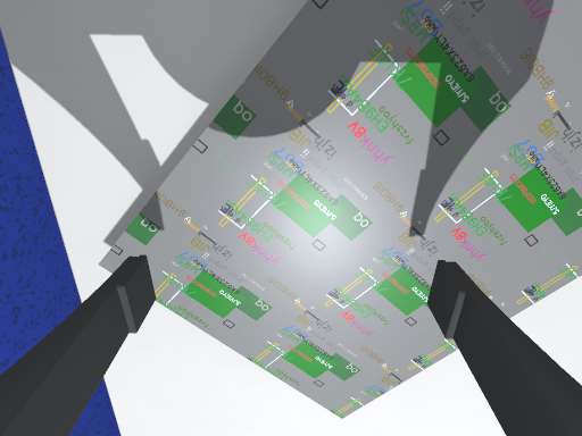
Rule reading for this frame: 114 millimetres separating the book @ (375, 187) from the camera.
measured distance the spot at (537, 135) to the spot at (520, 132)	6 millimetres
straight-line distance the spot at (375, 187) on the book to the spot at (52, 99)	115 millimetres
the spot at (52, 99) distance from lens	113 millimetres
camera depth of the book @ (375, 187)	114 millimetres
